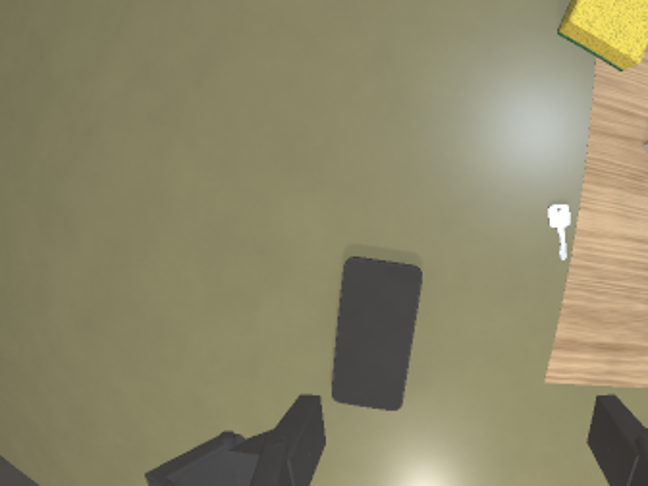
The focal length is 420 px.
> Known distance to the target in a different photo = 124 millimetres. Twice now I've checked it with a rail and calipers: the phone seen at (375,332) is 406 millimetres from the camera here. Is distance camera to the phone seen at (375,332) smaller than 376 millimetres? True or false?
false
